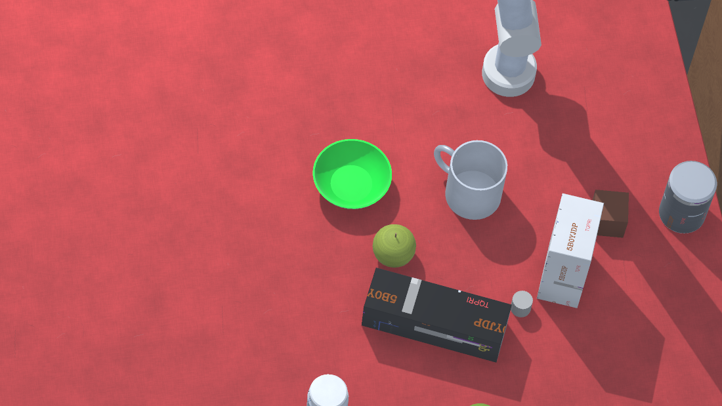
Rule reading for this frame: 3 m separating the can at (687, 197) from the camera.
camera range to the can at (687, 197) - 3 m
